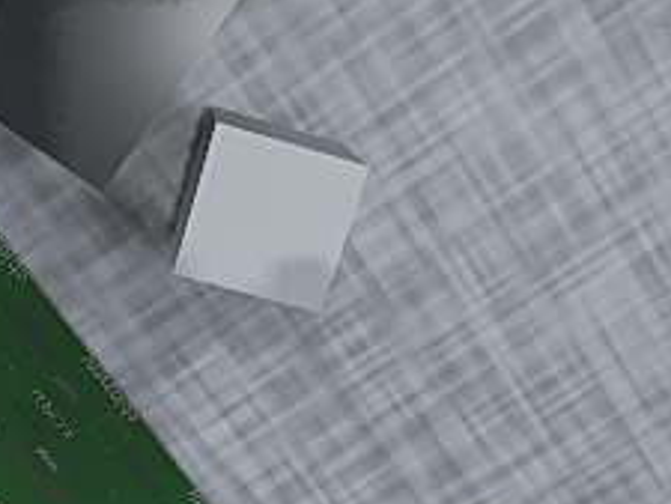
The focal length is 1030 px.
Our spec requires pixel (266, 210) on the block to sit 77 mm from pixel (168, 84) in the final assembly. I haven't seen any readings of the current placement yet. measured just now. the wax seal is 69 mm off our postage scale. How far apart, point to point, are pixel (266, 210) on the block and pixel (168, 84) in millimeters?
49 mm
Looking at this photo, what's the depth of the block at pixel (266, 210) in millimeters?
304 mm
